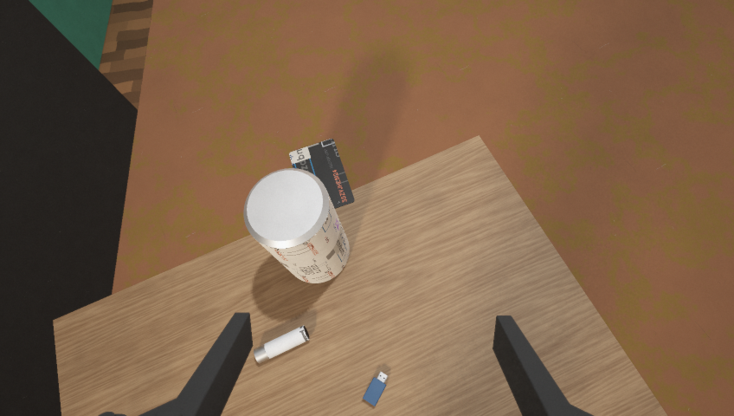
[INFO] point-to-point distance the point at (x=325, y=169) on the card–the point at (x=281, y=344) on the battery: 189 mm
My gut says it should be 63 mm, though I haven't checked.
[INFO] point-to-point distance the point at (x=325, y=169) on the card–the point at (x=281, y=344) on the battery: 189 mm
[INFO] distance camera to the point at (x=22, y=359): 570 mm
